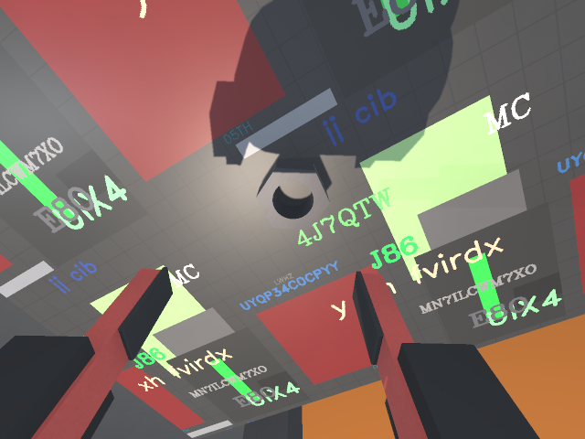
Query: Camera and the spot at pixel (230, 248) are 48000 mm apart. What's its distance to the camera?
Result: I think there's been a mix-up: it looks like 201 mm, not 48000 mm.
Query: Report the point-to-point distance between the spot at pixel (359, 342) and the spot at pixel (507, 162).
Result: About 180 mm
